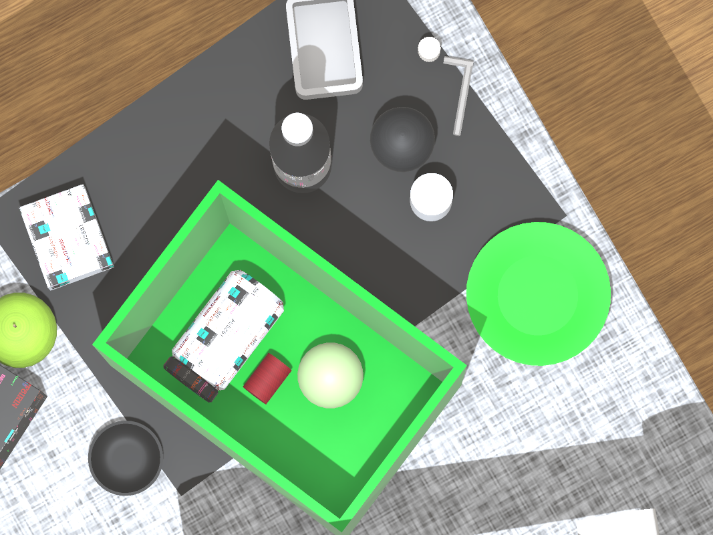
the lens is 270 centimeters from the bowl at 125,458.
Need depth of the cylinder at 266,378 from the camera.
268 centimeters
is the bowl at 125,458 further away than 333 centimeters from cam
No
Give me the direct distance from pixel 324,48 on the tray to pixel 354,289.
28 centimeters
